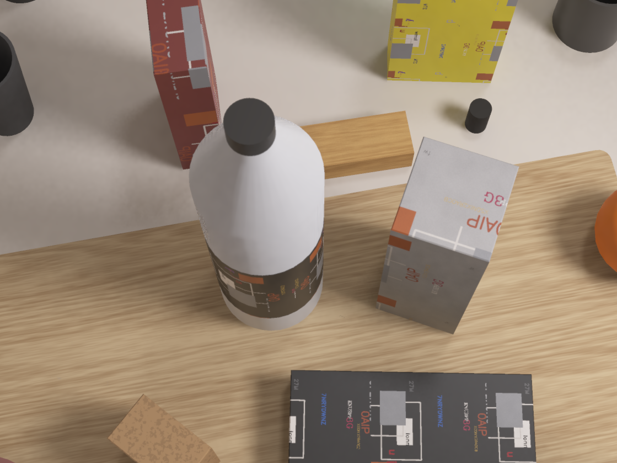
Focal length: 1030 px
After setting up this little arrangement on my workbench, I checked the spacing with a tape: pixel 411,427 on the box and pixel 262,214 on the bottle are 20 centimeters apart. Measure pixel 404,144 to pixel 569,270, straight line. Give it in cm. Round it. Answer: 14 centimeters
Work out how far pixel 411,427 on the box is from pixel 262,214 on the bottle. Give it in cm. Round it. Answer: 20 centimeters
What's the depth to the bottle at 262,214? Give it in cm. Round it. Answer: 50 centimeters
